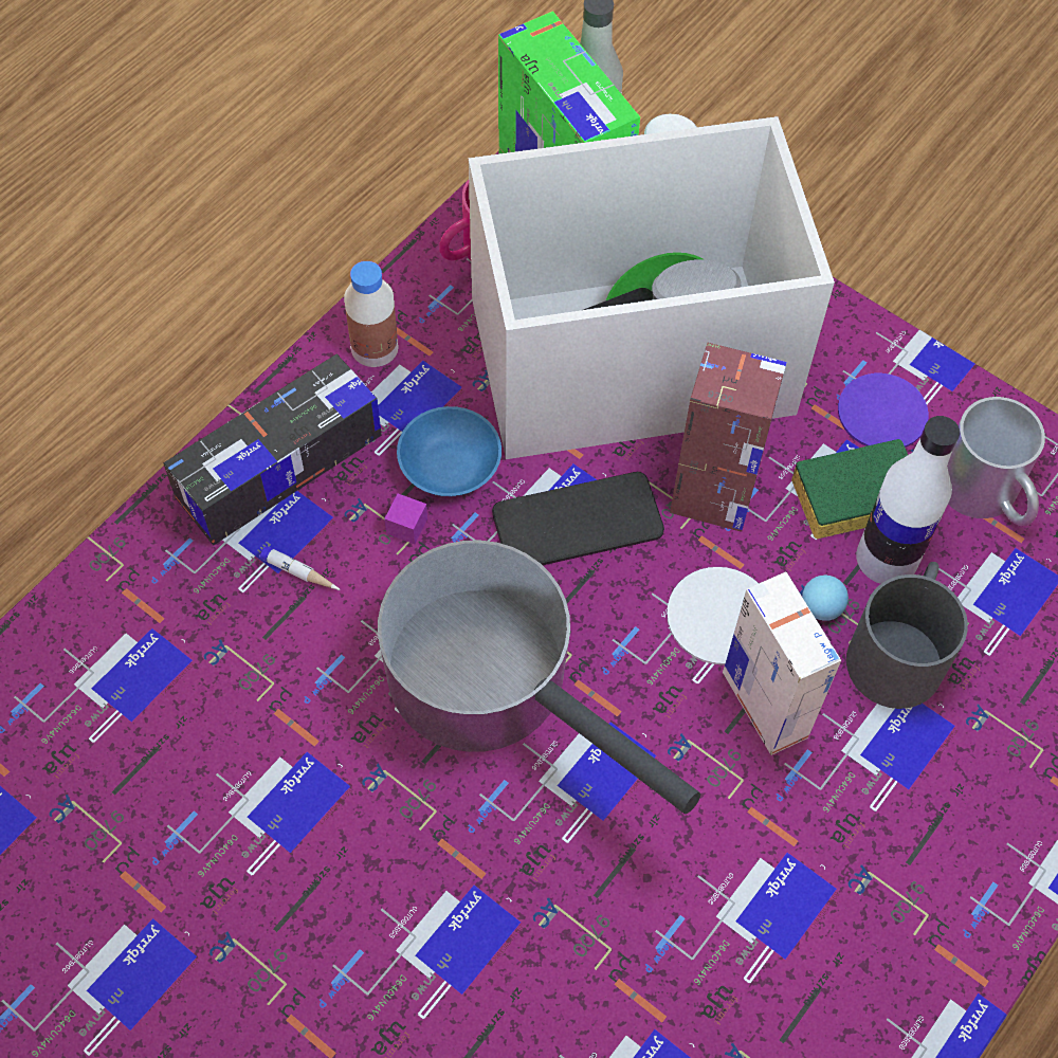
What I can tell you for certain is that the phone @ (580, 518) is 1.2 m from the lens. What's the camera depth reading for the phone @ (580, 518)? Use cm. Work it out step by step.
Depth = 120.0 cm (given)
No estimate is needed, so the answer is 120.0 cm.
